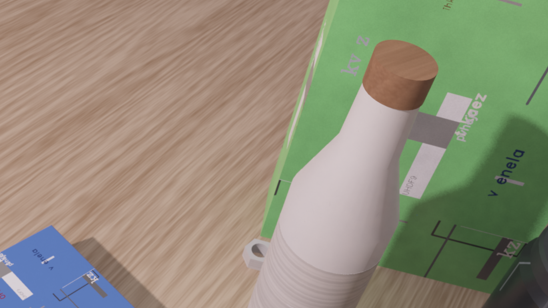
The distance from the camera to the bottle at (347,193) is 35.8 centimetres.
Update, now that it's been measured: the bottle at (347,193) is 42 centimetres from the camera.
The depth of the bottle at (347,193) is 42 centimetres.
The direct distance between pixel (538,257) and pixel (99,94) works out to 43.7 centimetres.
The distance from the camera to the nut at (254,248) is 62 centimetres.
